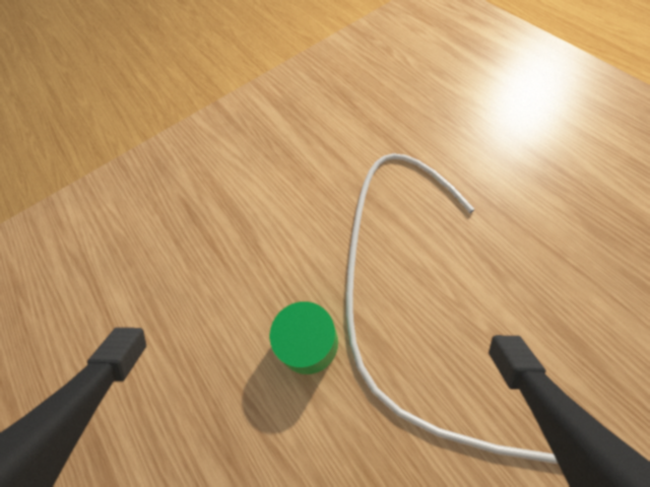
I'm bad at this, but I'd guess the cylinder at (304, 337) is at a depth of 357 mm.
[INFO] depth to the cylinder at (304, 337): 274 mm
